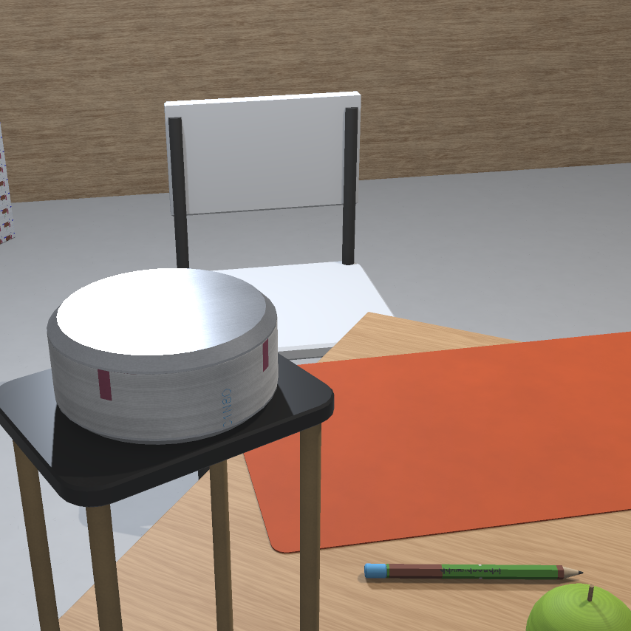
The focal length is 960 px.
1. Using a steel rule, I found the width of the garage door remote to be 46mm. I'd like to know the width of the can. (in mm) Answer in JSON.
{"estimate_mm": 81}
